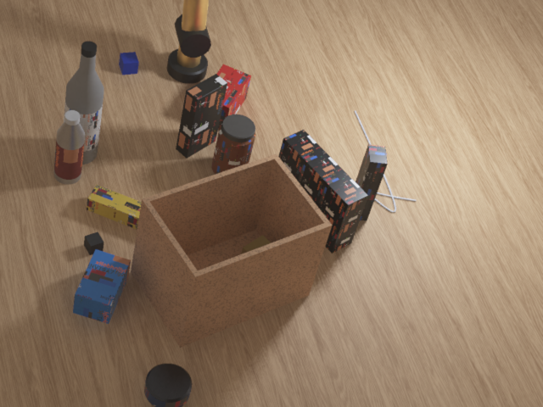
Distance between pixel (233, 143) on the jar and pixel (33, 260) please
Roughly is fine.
roughly 0.5 metres
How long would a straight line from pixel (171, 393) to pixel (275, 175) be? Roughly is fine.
Around 0.5 metres.
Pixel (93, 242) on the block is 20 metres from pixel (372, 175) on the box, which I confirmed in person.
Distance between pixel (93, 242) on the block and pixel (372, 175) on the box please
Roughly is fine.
That 20 metres doesn't fit this picture. I'd estimate 0.6 metres.
